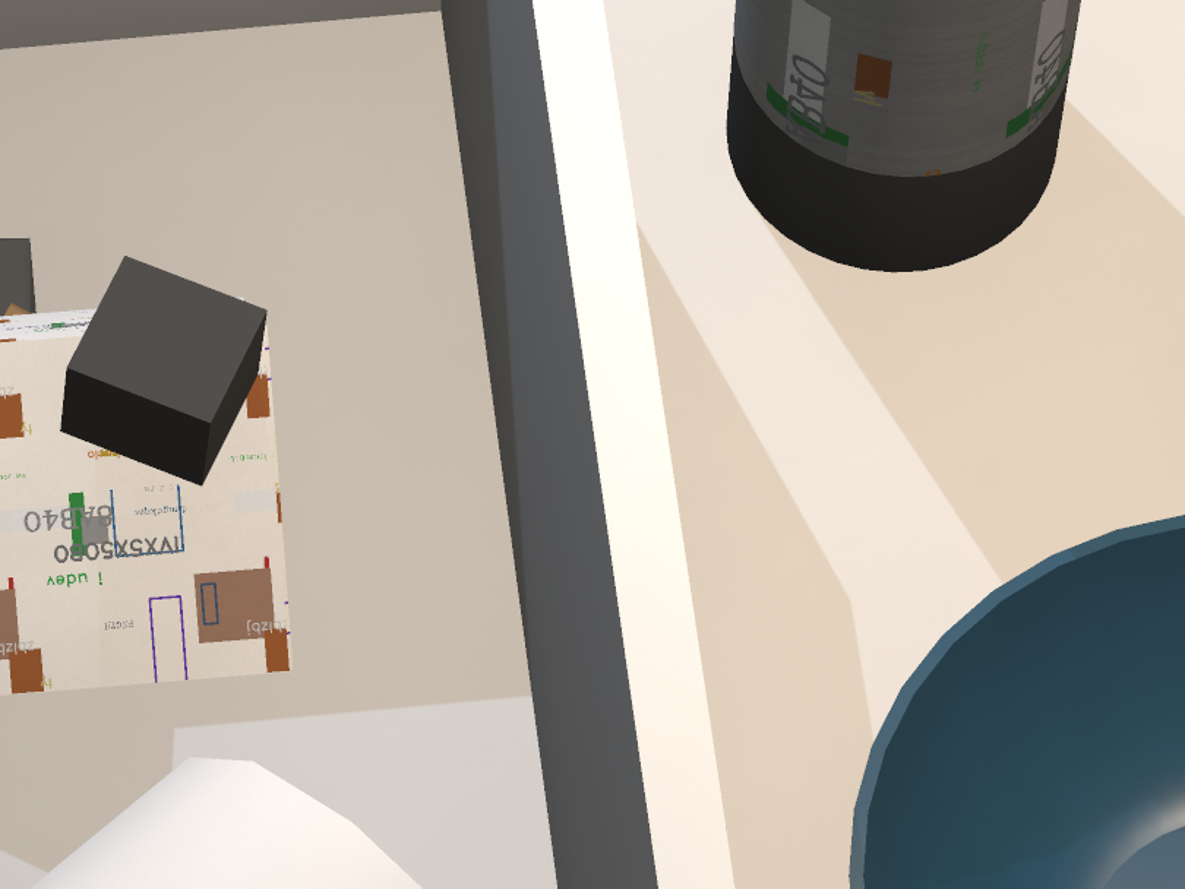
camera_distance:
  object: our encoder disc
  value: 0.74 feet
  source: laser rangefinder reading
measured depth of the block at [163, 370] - 4.2 feet
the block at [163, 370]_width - 0.1 feet
